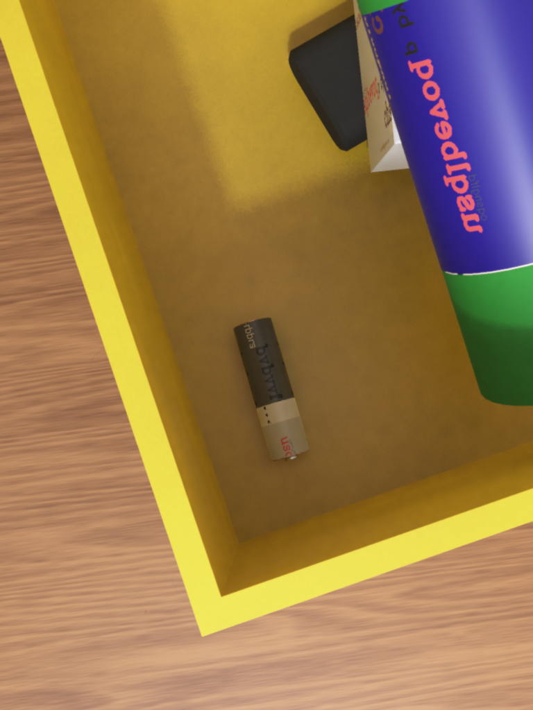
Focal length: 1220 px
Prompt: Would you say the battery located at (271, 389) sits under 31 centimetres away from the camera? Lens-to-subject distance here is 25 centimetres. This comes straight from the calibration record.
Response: Yes.

